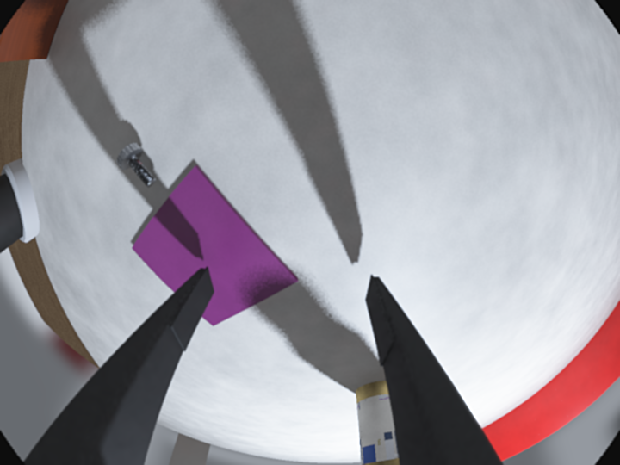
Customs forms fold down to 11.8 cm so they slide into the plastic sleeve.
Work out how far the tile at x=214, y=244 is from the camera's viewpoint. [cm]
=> 10.9 cm
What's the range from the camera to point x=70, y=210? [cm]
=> 10.6 cm
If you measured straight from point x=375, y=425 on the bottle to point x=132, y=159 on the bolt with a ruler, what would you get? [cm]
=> 24.5 cm
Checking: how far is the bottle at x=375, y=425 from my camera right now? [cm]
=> 13.5 cm
